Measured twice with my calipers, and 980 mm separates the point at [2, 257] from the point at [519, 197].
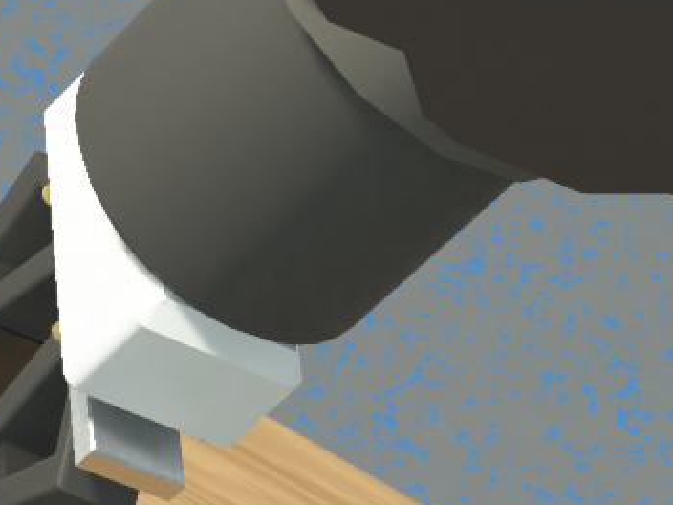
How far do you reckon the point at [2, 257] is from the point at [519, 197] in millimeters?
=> 980
